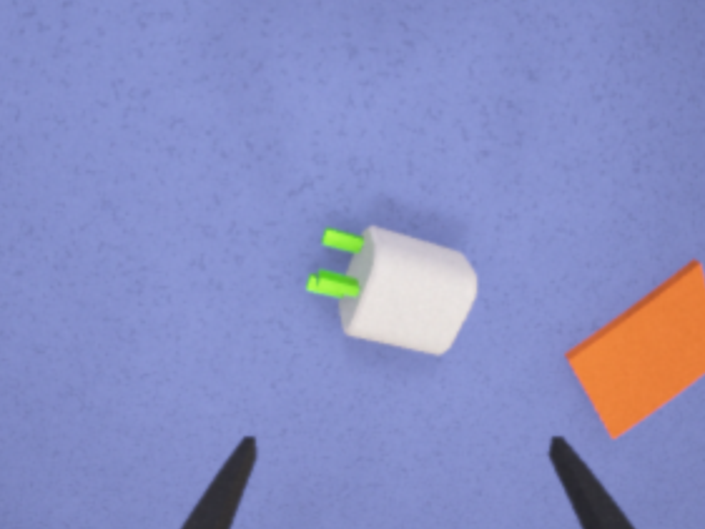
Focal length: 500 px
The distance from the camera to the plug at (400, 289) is 0.186 meters.
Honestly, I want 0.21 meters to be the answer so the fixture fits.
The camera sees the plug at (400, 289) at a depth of 0.186 meters.
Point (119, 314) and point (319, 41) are 0.149 meters apart.
